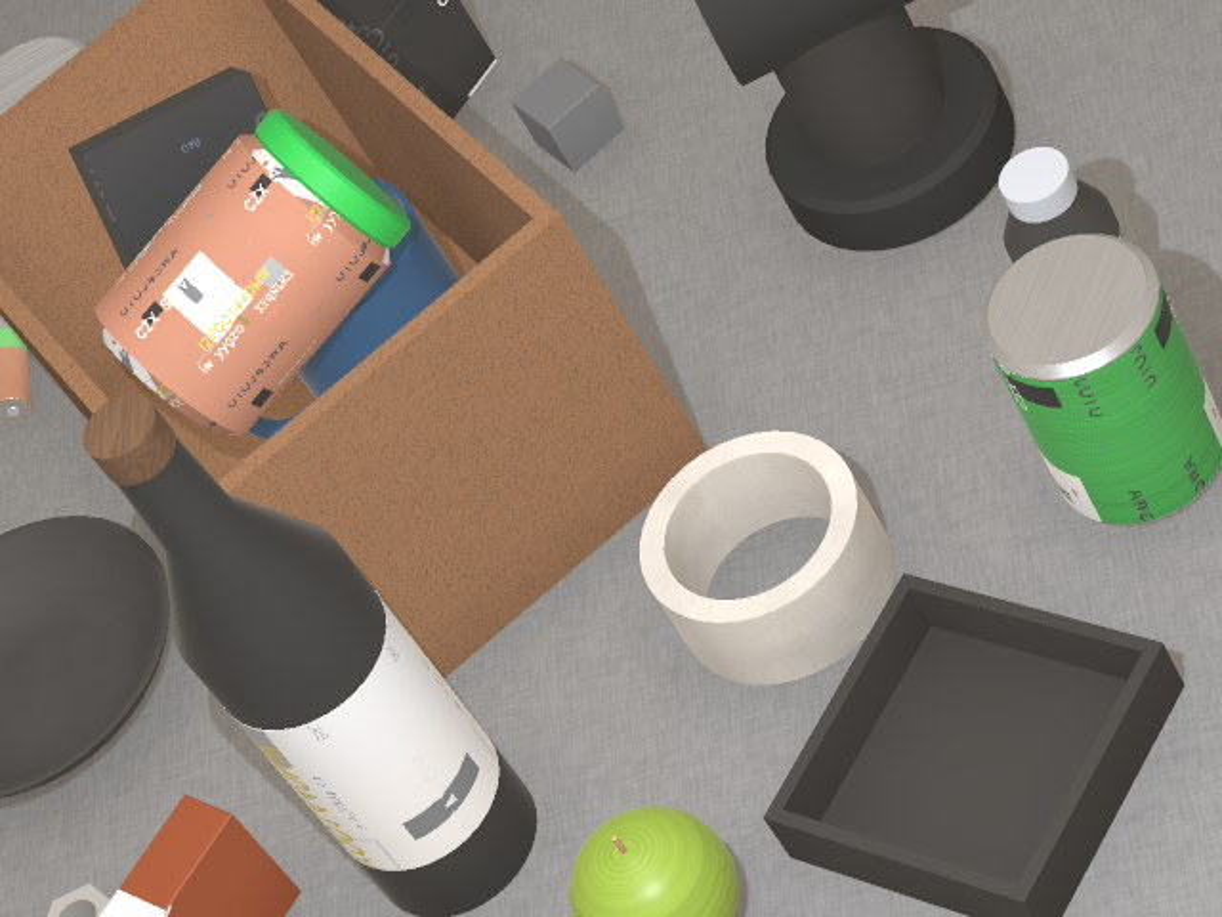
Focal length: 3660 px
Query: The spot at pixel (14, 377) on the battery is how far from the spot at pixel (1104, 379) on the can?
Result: about 0.63 metres
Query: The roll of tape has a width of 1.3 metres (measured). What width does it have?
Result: That 1.3 metres doesn't fit this picture. I'd estimate 0.1 metres.
